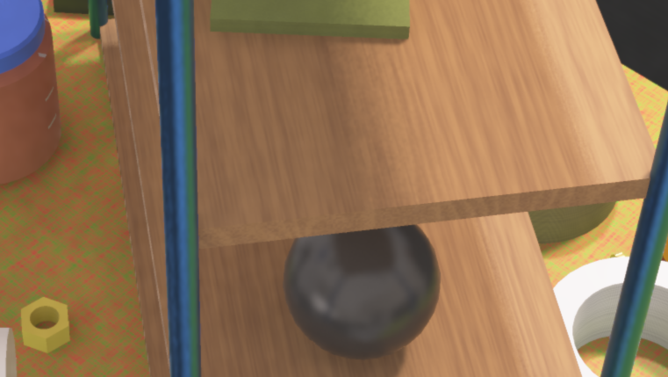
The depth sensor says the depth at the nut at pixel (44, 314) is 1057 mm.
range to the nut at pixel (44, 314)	1057 mm
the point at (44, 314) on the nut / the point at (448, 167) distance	426 mm
